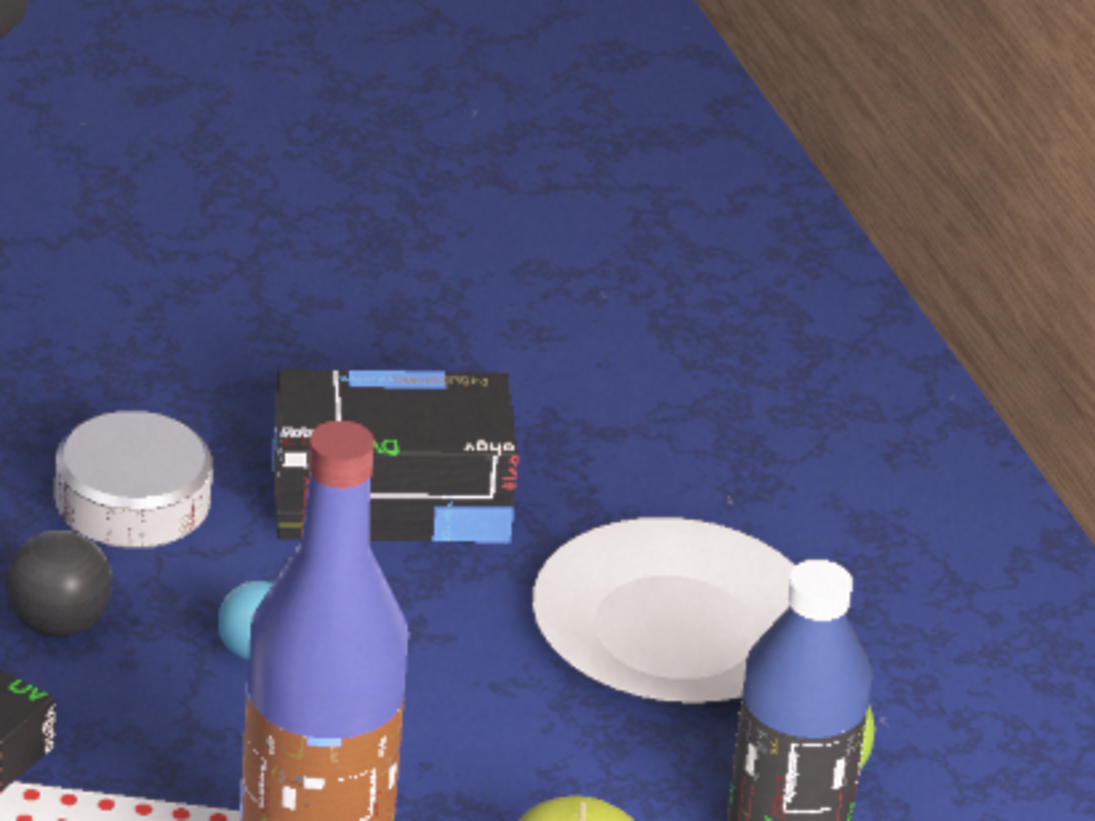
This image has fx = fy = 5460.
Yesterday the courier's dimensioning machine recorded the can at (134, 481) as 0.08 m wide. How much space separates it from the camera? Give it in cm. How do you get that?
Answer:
Physical size = 8.0 cm (as stated)
Edges: (57, 479), (209, 479)
Size in the image = 209 - 57 = 152 px
Depth = focal length * physical size / size in the image = 5460 * 8.0 / 152 = 287.4 cm
